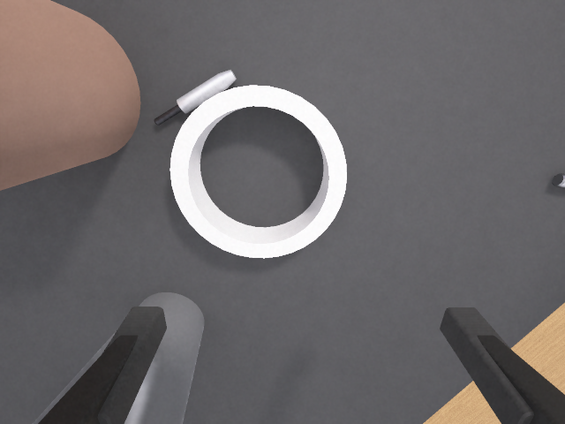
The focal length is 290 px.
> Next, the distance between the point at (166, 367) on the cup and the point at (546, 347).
~194.2 centimeters
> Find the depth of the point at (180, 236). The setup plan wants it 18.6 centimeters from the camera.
~19.6 centimeters
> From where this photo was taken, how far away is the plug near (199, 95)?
~15.6 centimeters
